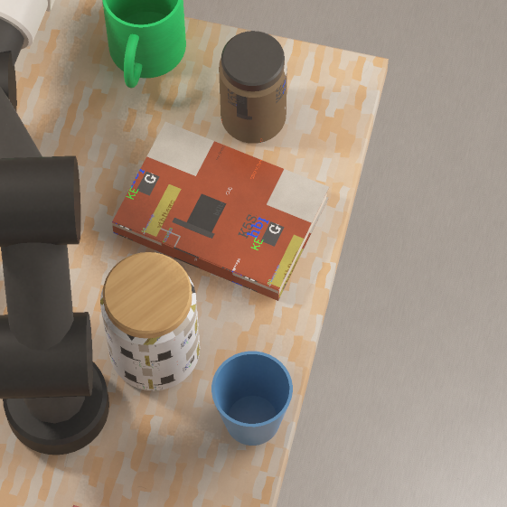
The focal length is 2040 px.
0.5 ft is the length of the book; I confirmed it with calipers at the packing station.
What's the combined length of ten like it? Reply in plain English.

It works out to 5 ft.

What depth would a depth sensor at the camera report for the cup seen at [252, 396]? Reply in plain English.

The camera is 5.4 ft from the cup seen at [252, 396].

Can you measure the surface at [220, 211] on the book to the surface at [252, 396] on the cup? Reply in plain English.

It comes to 0.5 ft.

